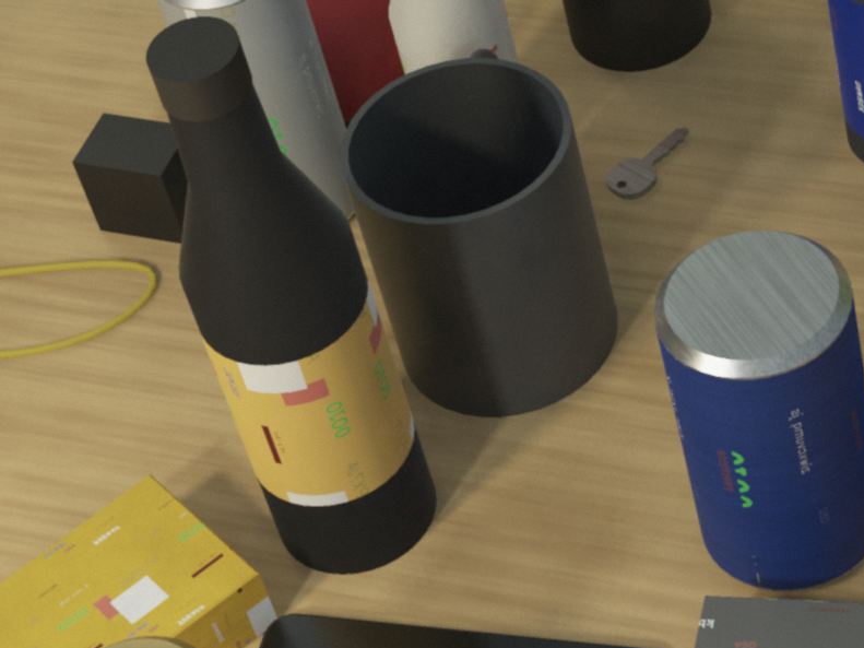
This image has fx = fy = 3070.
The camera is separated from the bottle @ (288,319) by 1.016 metres.
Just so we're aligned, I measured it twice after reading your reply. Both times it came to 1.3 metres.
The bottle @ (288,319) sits 1.3 metres from the camera.
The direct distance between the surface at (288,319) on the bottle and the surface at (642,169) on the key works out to 0.319 metres.
